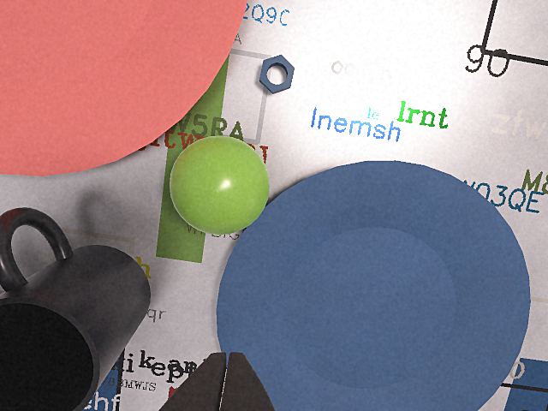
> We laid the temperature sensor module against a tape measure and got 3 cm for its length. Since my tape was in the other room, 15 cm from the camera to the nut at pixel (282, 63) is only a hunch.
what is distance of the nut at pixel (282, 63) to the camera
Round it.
22 cm.
